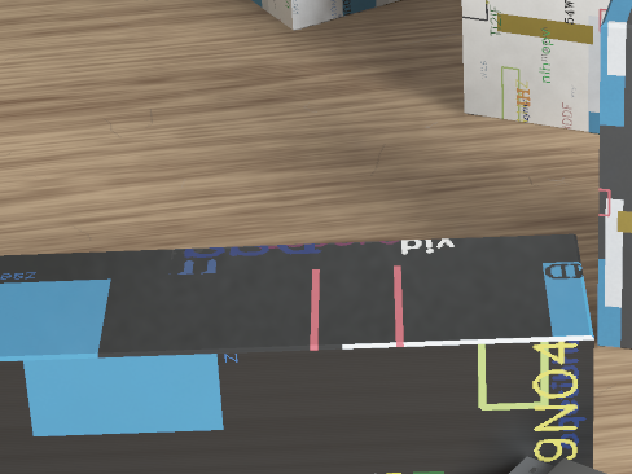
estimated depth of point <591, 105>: 68 cm
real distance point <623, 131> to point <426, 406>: 8 cm
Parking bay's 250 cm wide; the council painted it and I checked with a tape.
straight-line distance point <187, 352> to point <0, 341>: 4 cm
